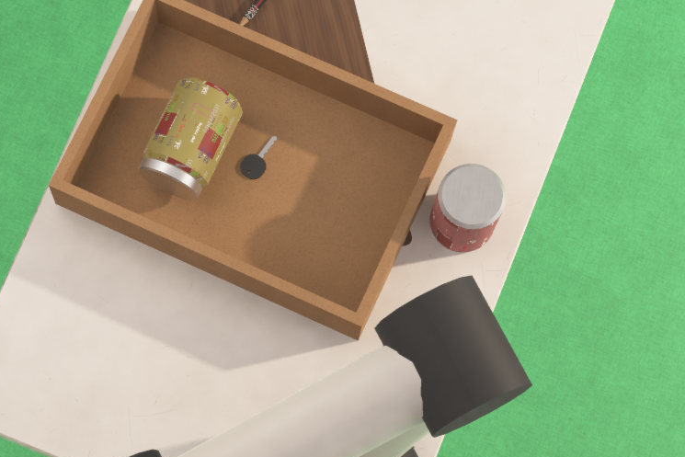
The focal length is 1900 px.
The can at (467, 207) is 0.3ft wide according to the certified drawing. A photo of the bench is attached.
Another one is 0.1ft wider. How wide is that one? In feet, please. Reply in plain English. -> It works out to 0.4ft.
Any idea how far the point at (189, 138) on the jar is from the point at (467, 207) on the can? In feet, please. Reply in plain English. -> It comes to 1.3ft.
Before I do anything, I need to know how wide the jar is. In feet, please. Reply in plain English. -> 0.3ft wide.
